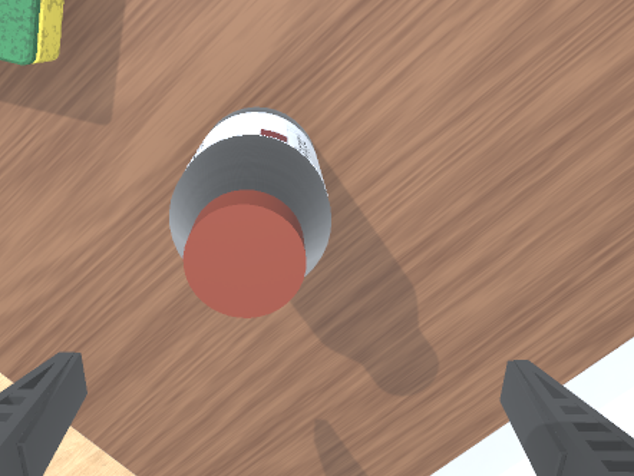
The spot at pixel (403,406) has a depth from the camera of 28.5 cm.
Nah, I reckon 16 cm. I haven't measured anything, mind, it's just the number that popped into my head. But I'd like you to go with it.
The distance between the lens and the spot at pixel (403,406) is 28.5 cm.
